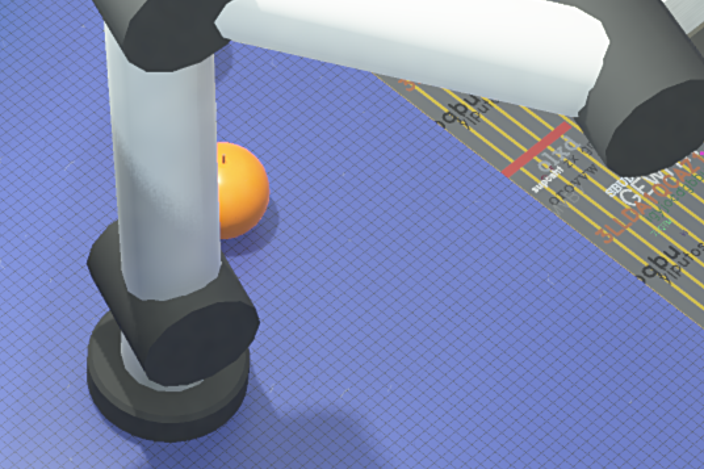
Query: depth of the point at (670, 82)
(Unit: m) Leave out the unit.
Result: 2.46
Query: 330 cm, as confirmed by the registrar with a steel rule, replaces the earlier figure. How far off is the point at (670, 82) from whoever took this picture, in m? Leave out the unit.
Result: 3.3
